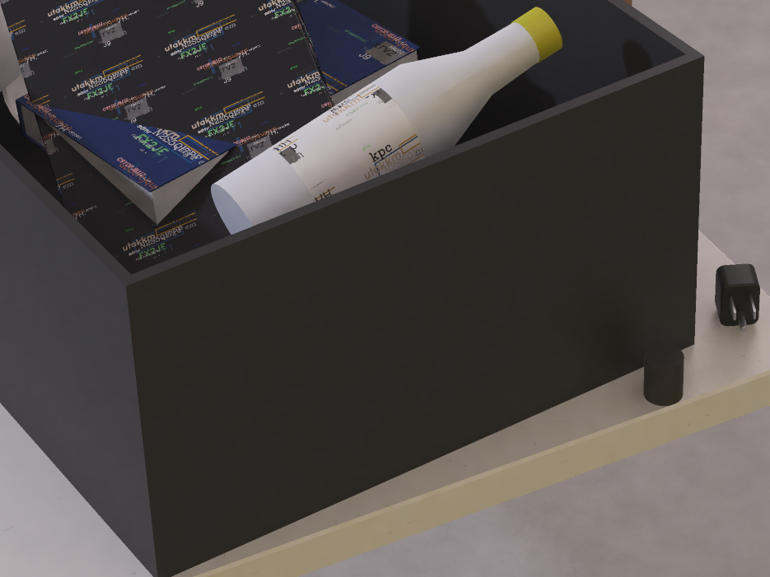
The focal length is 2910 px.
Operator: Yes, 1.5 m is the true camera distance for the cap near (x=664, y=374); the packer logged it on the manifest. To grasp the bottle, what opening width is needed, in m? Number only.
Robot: 0.04
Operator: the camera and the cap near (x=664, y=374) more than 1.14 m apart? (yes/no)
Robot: yes
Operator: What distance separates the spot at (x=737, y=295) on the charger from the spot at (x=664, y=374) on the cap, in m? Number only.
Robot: 0.08
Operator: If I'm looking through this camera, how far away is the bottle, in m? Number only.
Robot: 1.42
